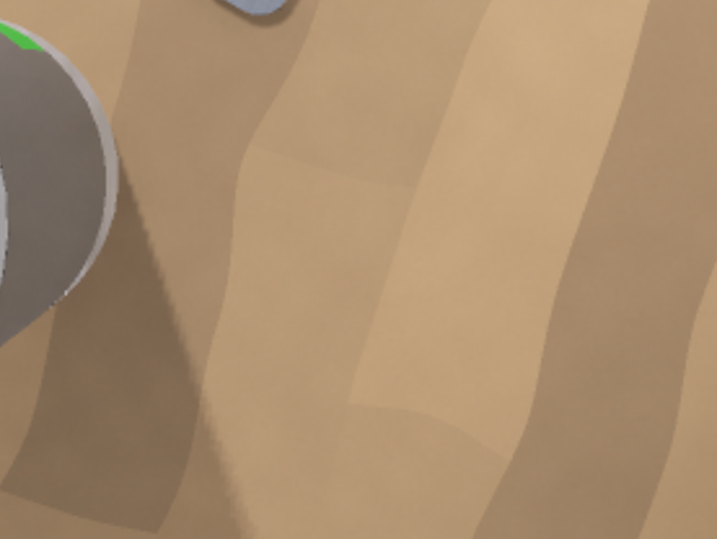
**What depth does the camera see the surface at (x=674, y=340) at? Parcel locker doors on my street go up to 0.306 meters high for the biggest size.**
That's 0.3 meters.

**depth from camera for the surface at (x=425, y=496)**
Maybe 0.304 meters.

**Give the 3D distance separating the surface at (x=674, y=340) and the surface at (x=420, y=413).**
Straight line: 0.054 meters.

